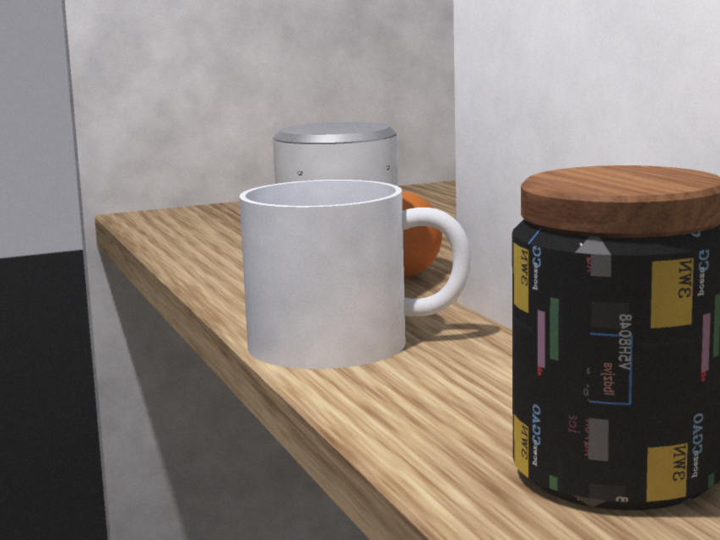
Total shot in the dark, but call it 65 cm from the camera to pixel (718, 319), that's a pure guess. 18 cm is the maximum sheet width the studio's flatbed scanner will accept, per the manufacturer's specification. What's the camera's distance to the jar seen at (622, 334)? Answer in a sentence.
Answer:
It's about 42 cm away.
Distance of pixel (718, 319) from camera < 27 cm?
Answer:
No.
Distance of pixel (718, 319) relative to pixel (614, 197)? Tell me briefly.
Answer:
Approximately 6 cm.
